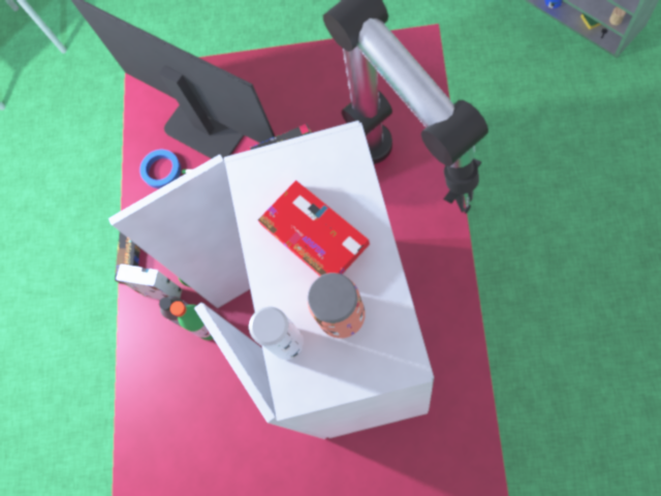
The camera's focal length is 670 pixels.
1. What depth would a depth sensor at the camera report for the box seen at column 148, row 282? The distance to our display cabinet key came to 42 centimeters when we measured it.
155.9 centimeters
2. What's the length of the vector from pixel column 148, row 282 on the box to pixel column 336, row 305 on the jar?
78.6 centimeters
